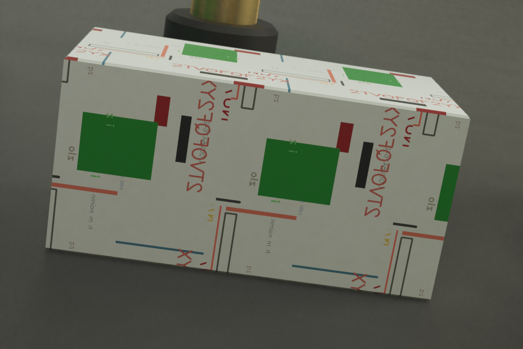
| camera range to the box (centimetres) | 31.3 |
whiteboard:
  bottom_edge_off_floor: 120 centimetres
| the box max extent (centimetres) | 12.7 |
